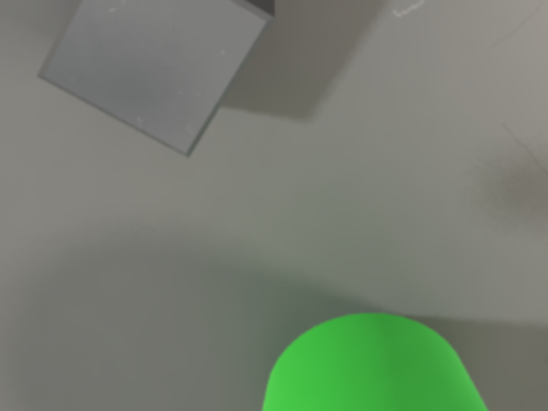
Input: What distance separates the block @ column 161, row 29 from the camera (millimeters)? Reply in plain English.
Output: I'd say 180 millimetres.
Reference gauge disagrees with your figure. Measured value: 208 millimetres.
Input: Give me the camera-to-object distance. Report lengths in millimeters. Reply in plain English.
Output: 208 millimetres, as you mentioned.
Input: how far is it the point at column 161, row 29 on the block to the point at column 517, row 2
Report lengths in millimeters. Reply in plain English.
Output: It comes to 97 millimetres.
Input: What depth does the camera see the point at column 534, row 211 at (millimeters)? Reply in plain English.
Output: Depth: 273 millimetres.
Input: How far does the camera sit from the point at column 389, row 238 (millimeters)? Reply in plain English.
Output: It's 277 millimetres away.
